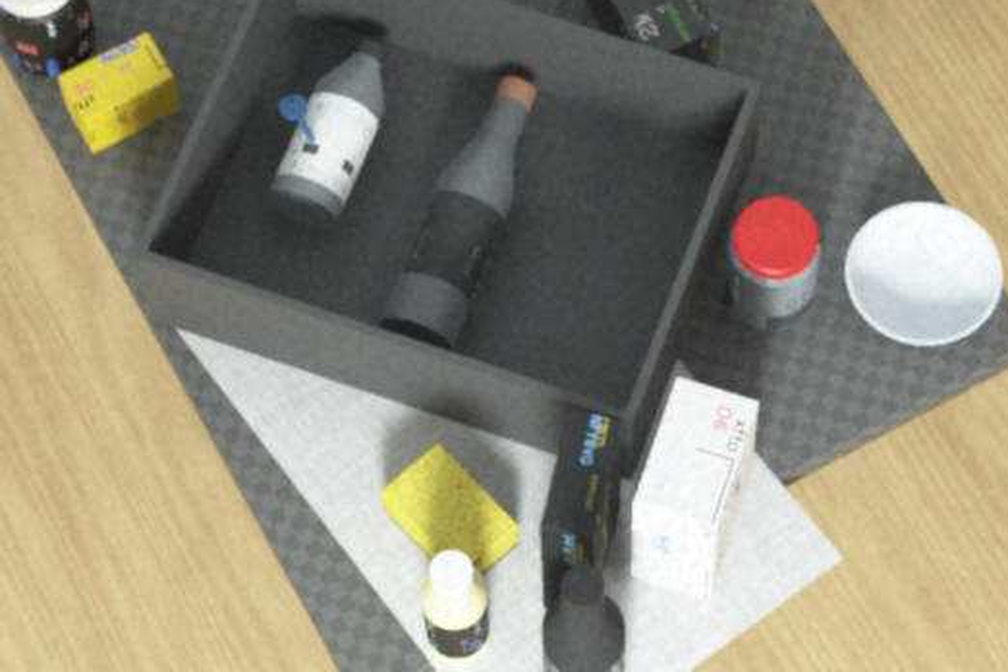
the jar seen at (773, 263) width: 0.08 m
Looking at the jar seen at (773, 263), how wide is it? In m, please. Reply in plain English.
0.08 m, as you mentioned.
